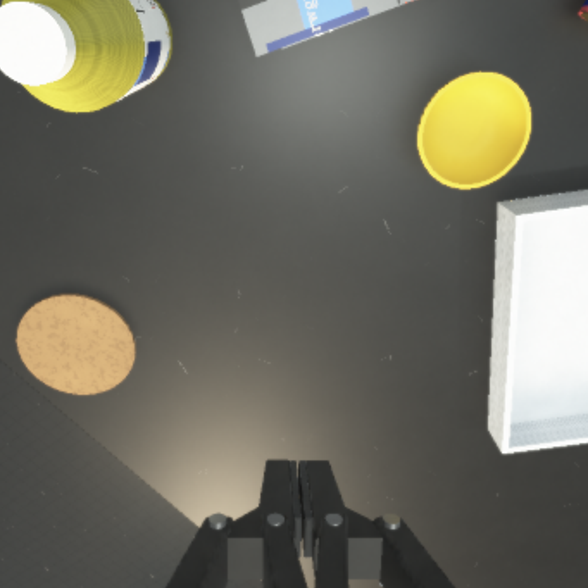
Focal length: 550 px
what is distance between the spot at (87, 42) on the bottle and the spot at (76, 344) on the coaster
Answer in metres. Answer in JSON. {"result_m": 0.3}
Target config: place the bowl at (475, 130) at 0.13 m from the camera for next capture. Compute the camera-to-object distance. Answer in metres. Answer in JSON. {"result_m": 0.42}
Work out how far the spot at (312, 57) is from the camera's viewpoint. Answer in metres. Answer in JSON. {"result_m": 0.39}
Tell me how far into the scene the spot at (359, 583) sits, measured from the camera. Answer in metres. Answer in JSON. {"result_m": 0.64}
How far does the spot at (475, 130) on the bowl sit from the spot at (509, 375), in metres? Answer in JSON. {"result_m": 0.21}
